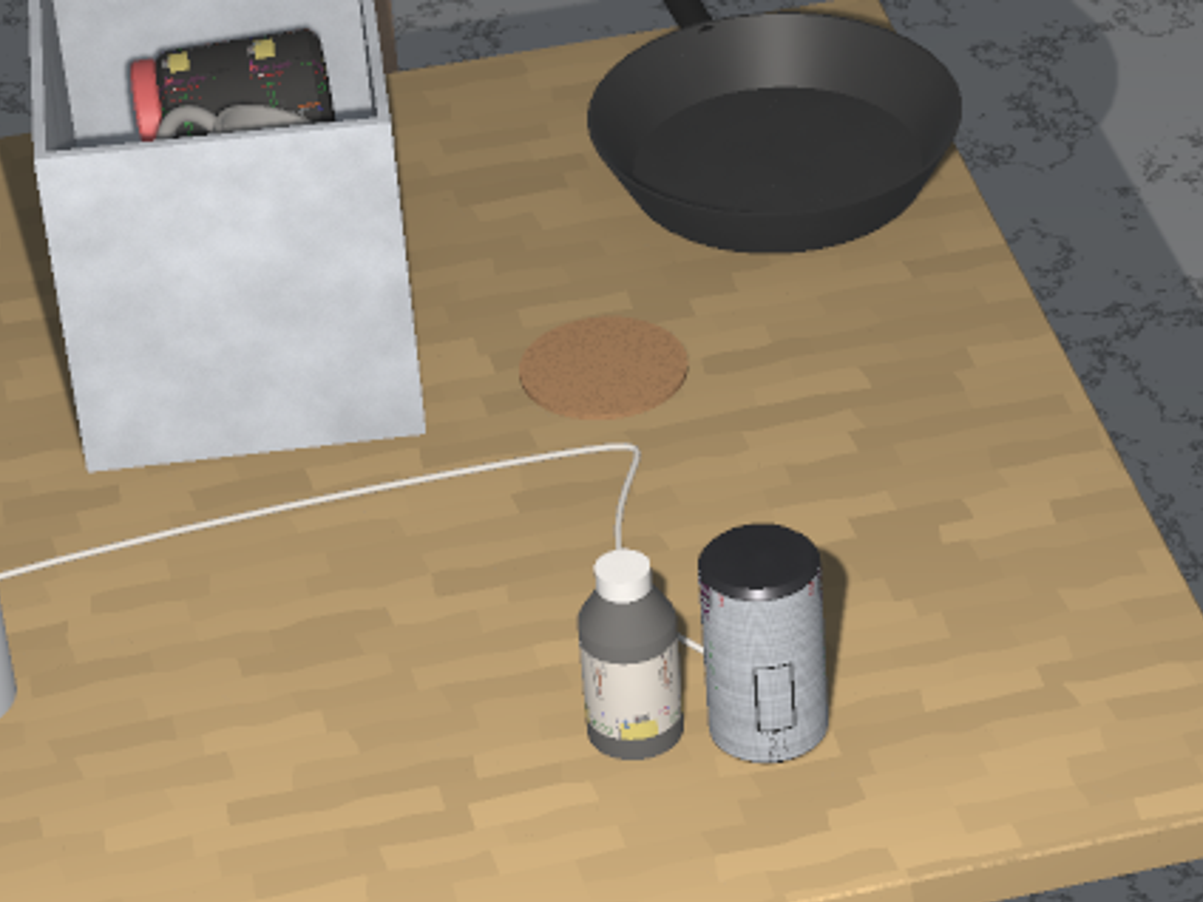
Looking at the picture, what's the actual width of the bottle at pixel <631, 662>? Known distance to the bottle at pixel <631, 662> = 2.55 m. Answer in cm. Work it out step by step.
Depth ≈ 255.0 cm (given)
Opposite edges: (583, 659), (676, 650)
Size in pixels = √((676 - 583)² + (659 - 650)²) = 93 px
Focal length ≈ 4720 px
Physical size = depth · size in pixels / focal length = 255.0 · 93 / 4720 = 5.0 cm
